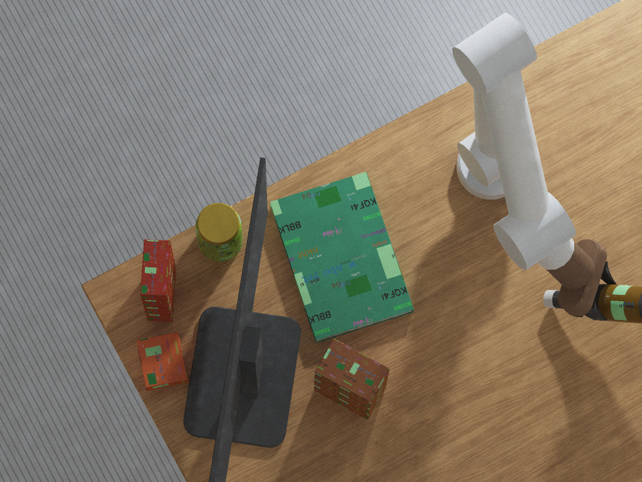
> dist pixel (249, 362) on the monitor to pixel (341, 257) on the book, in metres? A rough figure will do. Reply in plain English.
Looks like 0.4 metres.
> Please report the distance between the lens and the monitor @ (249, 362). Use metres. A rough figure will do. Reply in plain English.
3.4 metres.
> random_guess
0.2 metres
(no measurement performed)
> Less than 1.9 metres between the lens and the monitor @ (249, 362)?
no
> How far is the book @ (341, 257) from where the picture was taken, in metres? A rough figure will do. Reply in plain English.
Its depth is about 3.8 metres.
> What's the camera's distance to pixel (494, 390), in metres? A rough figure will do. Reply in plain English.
Roughly 3.7 metres from the viewpoint.
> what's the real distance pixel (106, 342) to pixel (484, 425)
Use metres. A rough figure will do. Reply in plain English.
1 metre
